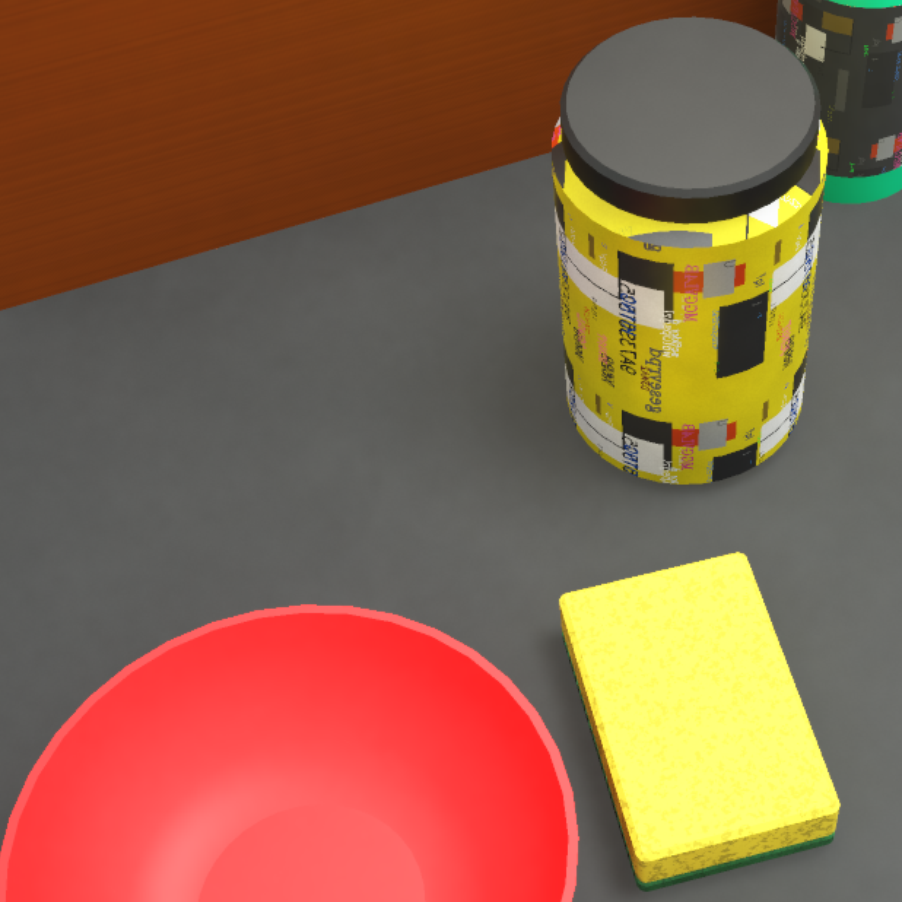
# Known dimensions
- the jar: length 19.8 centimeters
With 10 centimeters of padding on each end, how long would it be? It works out to 39.8 centimeters.
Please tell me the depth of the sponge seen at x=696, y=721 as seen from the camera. That's 71.1 centimeters.
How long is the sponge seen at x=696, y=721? It's 12.5 centimeters long.
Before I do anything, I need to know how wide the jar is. 10.2 centimeters wide.
